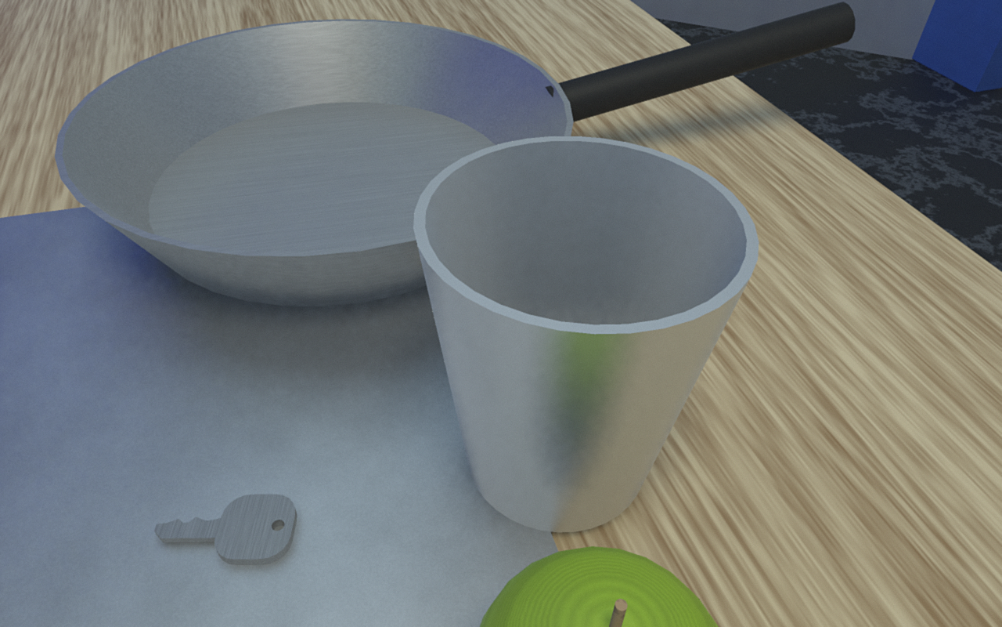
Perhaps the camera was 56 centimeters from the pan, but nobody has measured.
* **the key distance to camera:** 23 centimeters
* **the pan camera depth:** 41 centimeters
